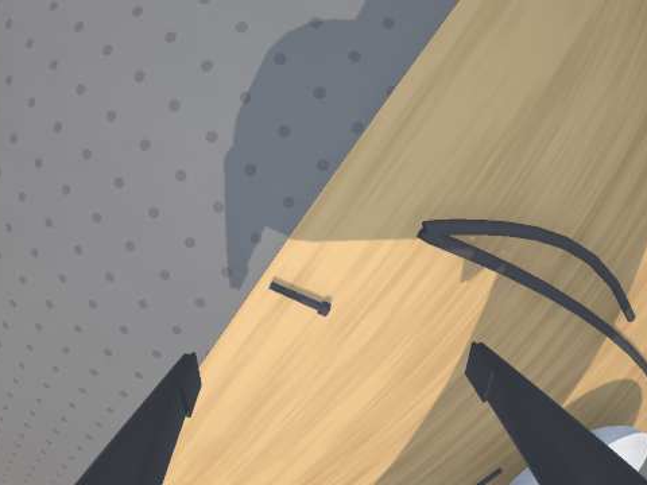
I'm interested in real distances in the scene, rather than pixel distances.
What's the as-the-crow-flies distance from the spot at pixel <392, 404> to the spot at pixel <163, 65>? 0.151 meters.
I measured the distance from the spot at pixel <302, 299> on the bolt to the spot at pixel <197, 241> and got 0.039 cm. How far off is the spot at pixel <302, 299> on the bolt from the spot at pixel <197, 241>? 0.039 cm can't be right. It looks like about 0.039 meters.
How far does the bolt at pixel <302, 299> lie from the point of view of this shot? 0.119 meters.
